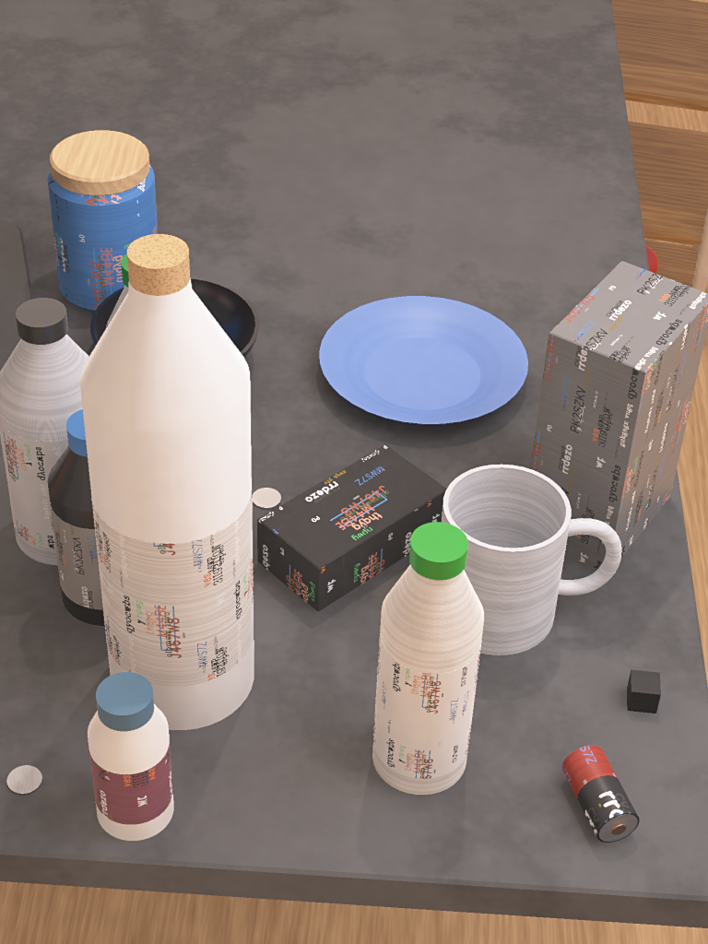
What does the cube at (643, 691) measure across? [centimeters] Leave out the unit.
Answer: 2
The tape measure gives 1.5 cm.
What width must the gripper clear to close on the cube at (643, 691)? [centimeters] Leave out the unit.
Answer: 1.5
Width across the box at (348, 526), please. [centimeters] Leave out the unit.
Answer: 5.3
